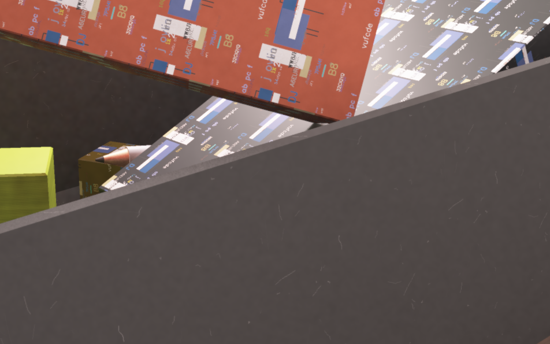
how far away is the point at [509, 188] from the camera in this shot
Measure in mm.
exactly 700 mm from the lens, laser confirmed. From what you told me, 700 mm.
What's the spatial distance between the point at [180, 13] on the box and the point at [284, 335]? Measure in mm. It comes to 203 mm.
